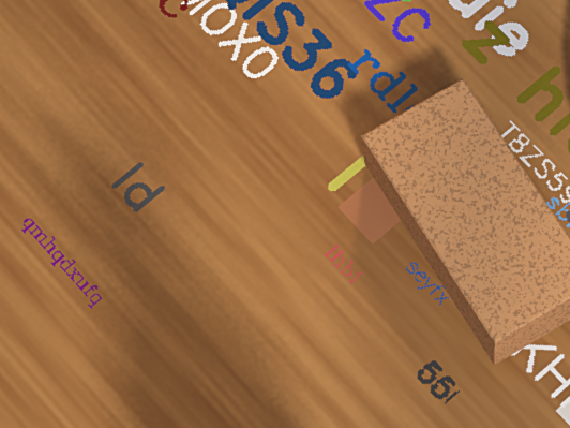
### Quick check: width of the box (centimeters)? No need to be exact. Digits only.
5

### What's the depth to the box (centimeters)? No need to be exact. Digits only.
89

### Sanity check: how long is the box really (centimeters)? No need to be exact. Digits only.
11

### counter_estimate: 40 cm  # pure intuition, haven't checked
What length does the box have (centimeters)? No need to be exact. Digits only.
11

